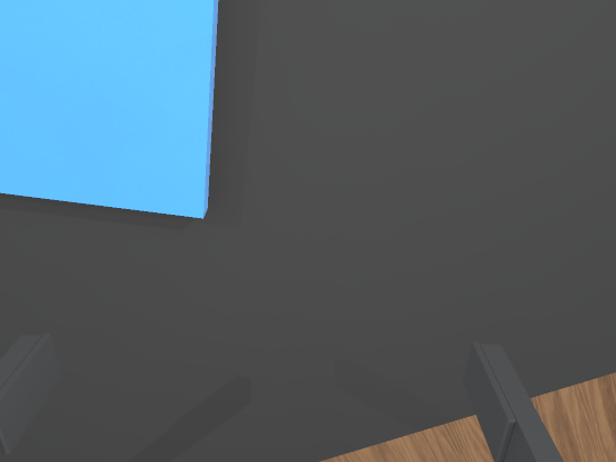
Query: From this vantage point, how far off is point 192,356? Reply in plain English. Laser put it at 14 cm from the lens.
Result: 14 cm from the camera.
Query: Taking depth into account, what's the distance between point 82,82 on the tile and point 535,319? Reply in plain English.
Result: Straight line: 13 cm.
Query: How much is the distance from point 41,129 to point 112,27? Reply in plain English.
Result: I get 3 cm.
